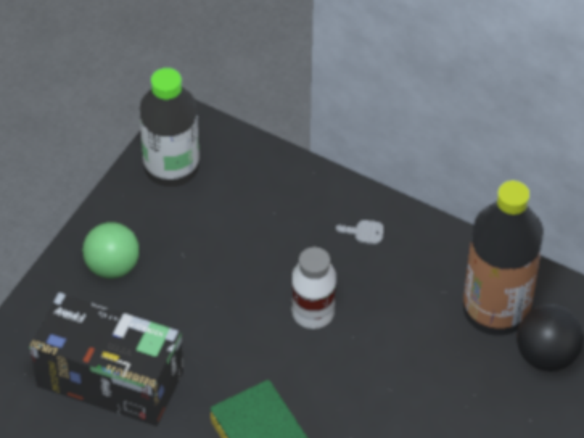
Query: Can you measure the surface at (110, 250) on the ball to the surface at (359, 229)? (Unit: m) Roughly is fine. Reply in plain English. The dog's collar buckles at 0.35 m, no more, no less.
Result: The surface at (110, 250) on the ball and the surface at (359, 229) are 0.3 m apart.
